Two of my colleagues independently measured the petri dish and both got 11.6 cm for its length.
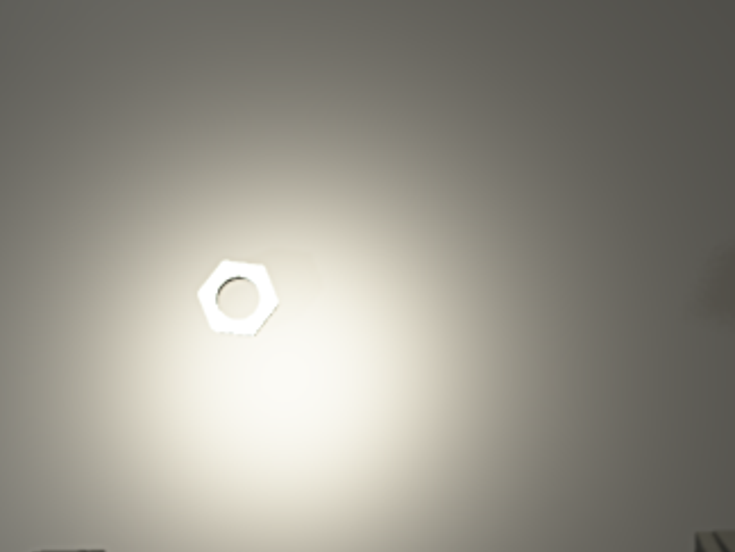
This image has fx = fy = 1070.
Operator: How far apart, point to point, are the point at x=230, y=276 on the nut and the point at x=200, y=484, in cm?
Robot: 4 cm
